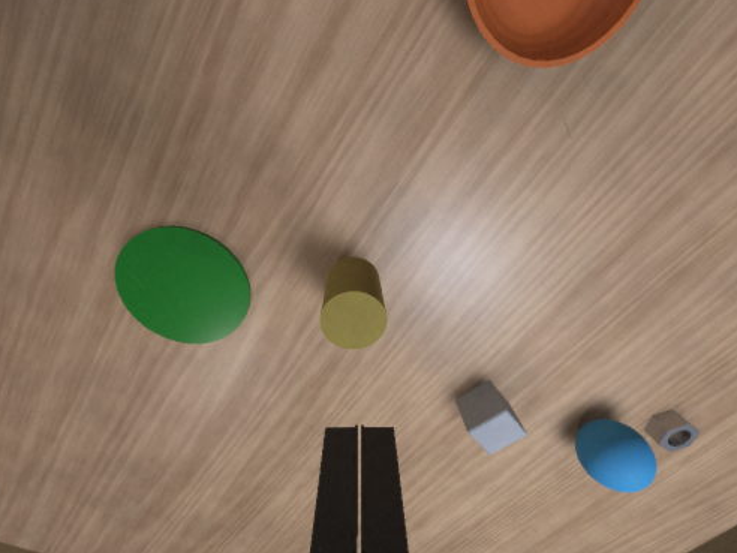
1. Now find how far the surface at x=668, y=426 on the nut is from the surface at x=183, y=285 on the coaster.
~0.435 m
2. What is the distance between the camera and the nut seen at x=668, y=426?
~0.289 m
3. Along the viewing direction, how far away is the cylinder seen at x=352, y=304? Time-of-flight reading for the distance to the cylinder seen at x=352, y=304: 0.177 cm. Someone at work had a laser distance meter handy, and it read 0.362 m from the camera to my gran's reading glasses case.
0.177 cm can't be right. It looks like about 0.177 m.
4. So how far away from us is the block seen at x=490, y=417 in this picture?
~0.247 m
